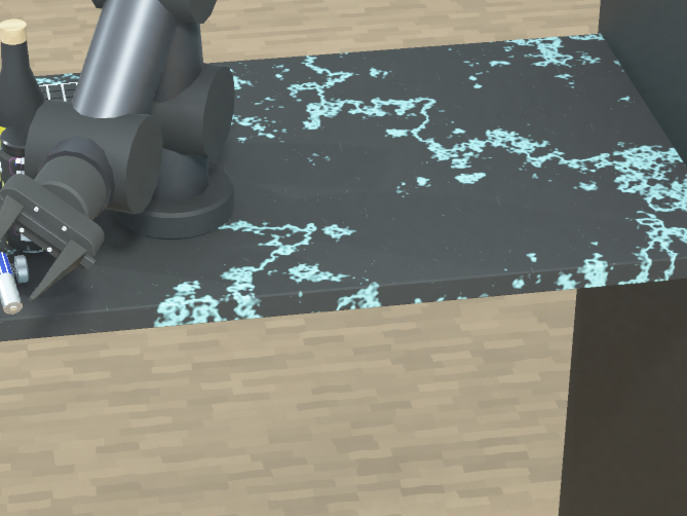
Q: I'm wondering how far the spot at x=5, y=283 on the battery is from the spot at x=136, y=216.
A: Approx. 0.41 meters.
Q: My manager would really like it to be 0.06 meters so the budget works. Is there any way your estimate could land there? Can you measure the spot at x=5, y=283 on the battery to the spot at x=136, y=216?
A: Approx. 0.41 meters.
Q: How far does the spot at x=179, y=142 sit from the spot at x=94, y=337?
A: Approx. 1.62 meters.
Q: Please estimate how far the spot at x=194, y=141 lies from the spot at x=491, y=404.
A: Approx. 1.53 meters.
